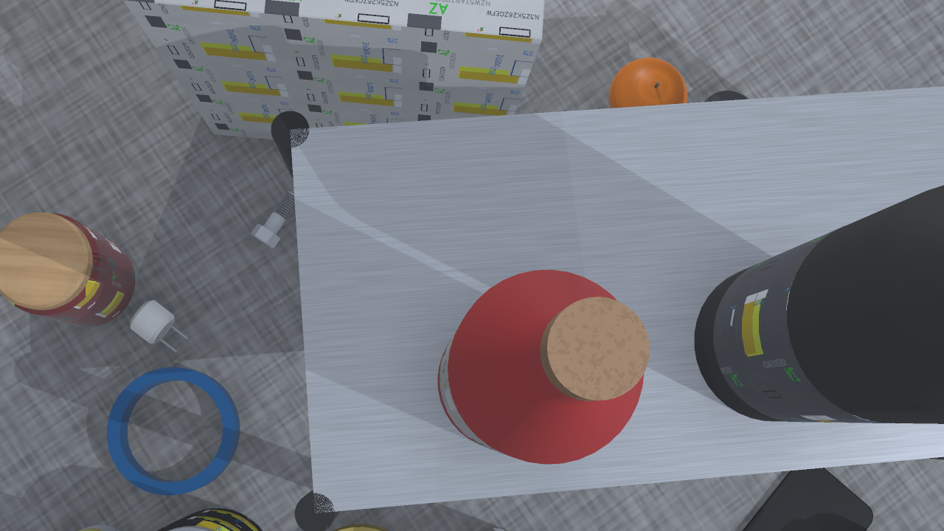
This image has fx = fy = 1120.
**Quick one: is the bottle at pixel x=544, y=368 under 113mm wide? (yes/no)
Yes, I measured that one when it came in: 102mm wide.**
Yes

